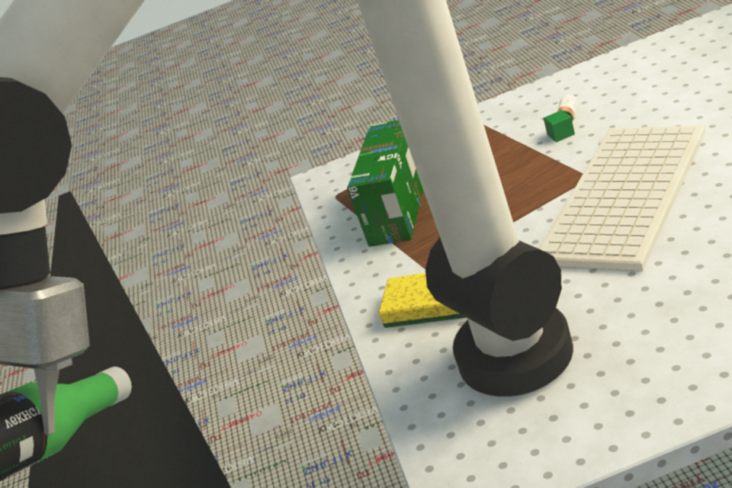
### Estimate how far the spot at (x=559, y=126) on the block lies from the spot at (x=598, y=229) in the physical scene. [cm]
27 centimetres

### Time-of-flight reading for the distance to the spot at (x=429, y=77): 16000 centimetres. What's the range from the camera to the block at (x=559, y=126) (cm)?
141.1 centimetres

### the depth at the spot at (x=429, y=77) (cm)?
It looks closer to 85.1 centimetres, so I'd double-check that 16000 centimetres.

